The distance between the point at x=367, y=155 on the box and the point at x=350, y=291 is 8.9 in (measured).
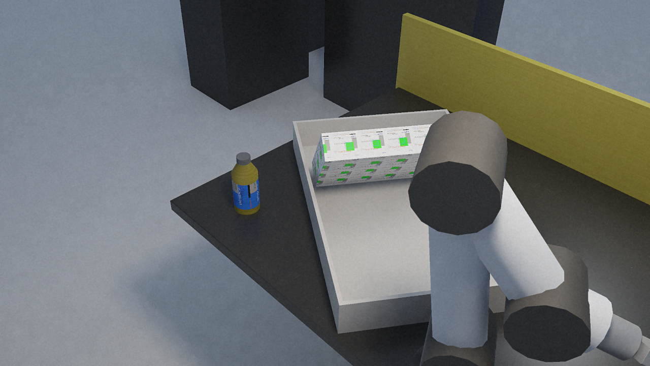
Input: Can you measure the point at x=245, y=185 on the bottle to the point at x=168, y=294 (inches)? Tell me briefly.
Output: It comes to 30.7 in.
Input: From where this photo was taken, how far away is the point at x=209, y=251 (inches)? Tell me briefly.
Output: 72.1 in from the camera.
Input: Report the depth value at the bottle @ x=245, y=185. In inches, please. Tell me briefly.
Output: The depth is 41.2 in.
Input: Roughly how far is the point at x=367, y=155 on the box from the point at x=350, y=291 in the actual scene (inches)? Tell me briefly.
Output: 8.9 in, going by the figure you gave.
